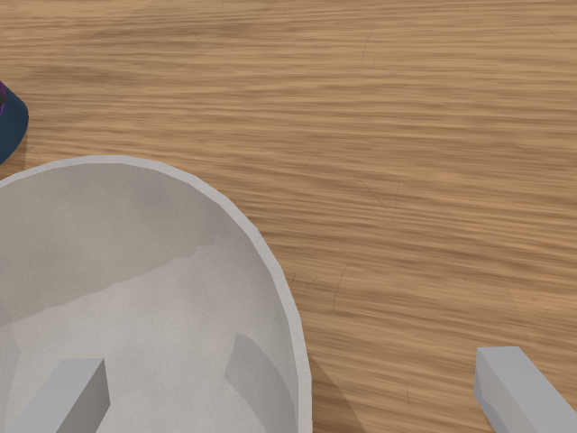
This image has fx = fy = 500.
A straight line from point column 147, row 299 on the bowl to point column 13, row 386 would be 54 mm long.
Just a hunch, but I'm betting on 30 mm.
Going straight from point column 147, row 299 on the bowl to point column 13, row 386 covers 54 mm.
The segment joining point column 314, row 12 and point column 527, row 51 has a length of 91 mm.
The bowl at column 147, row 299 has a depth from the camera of 171 mm.
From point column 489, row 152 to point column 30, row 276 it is 165 mm.
